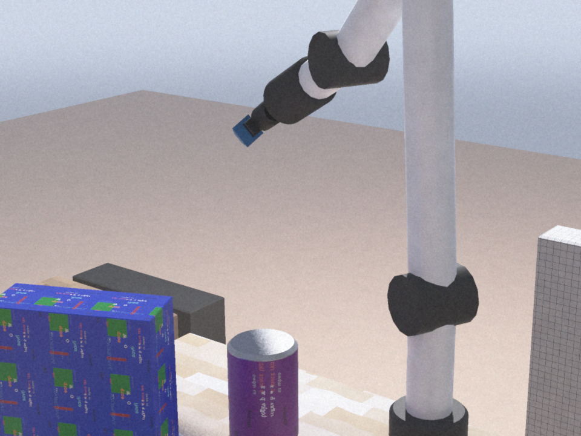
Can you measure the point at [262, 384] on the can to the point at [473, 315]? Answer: 8.8 inches
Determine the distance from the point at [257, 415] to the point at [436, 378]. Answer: 7.3 inches
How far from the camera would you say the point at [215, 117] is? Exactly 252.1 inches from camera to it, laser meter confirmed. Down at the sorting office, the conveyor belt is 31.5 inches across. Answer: 252.1 inches
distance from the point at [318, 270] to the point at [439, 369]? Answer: 112.7 inches
